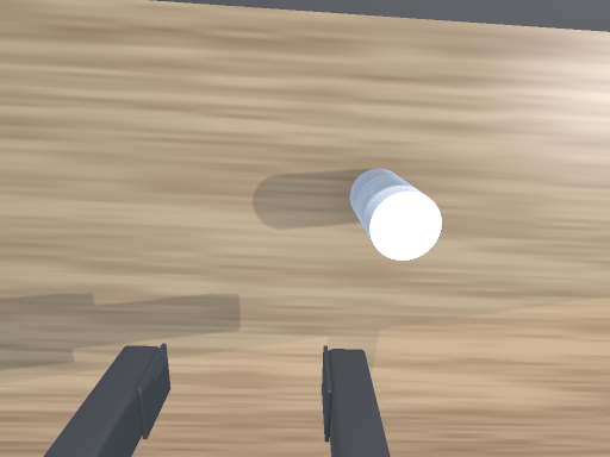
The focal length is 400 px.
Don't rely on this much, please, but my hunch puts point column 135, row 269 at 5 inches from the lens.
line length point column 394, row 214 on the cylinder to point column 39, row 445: 8 inches
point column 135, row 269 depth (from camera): 7 inches
